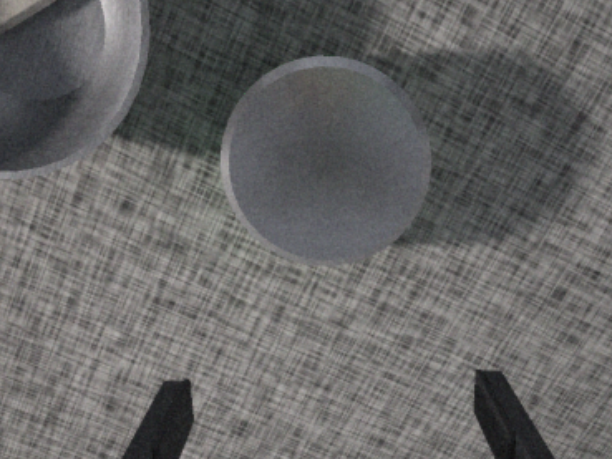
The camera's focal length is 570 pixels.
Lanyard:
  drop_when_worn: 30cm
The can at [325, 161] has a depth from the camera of 23cm.
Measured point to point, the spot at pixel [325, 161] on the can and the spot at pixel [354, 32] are 6cm apart.
